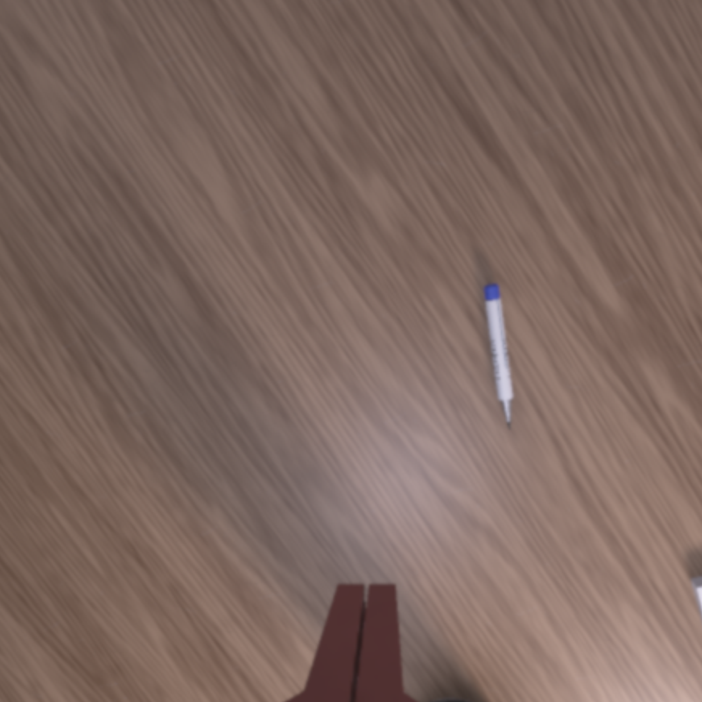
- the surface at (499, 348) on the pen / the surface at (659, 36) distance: 17.7 centimeters
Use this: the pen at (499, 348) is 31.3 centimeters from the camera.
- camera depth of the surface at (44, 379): 38.1 centimeters
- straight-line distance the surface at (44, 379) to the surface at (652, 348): 37.7 centimeters
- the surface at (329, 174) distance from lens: 32 centimeters
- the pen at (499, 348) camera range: 31.3 centimeters
